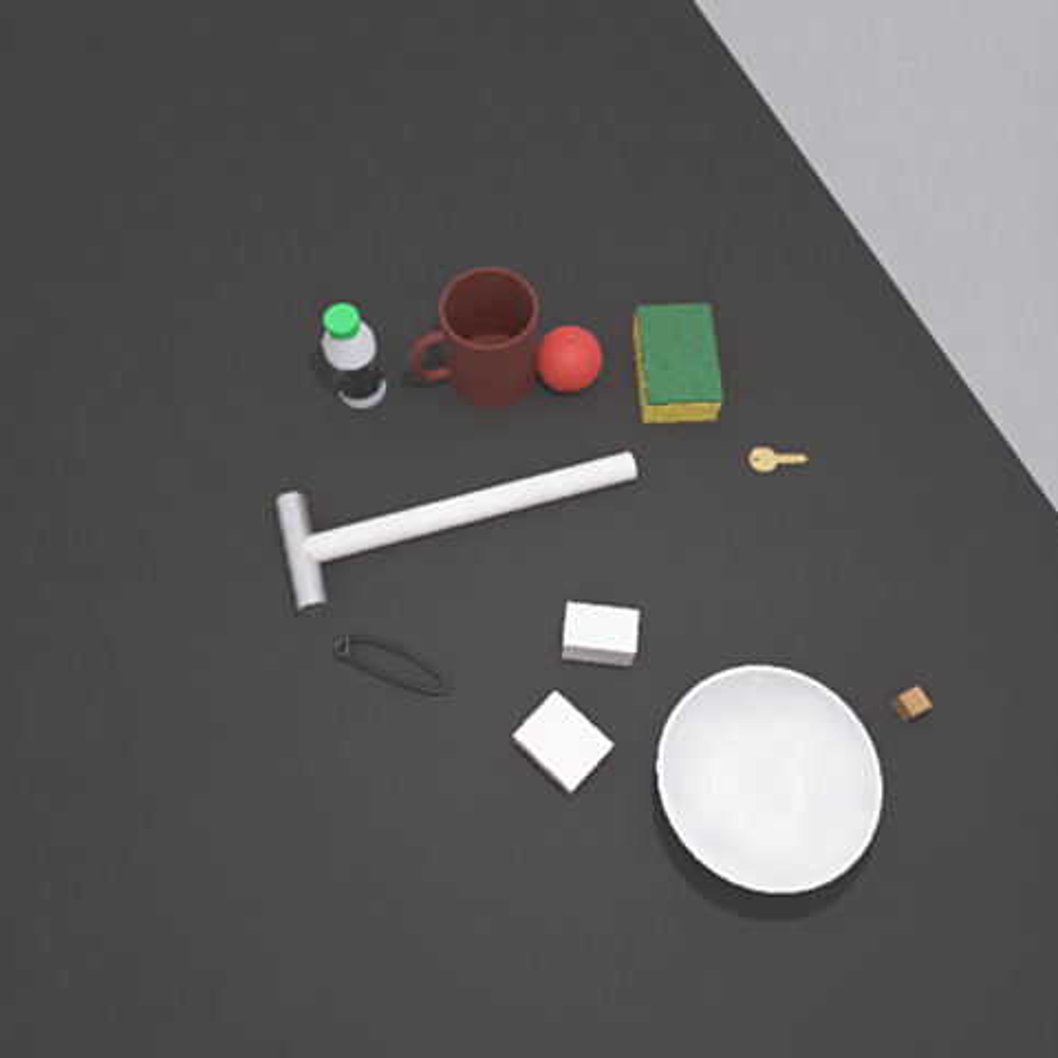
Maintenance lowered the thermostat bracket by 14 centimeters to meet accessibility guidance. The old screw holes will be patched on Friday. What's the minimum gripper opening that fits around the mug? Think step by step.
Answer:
Depth ≈ 88.2 cm
Opposite edges: (442, 313), (534, 360)
Apparent size = √((534 - 442)² + (360 - 313)²) = 103 px
Focal length ≈ 950 px
Physical size = depth · apparent size / focal length = 88.2 · 103 / 950 = 9.6 cm
